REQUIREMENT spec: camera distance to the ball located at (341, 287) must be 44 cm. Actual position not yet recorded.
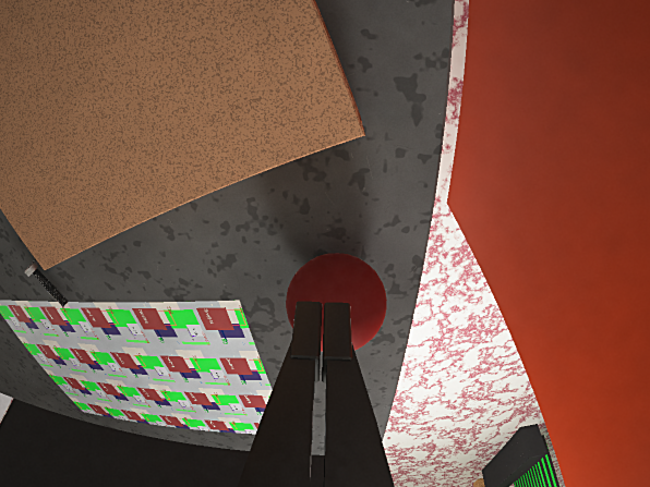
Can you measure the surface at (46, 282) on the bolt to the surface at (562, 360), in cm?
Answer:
57.9 centimetres
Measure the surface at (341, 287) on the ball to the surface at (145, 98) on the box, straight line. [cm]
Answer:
12.6 centimetres
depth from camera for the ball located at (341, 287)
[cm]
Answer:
17.6 centimetres
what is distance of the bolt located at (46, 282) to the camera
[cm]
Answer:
23.1 centimetres
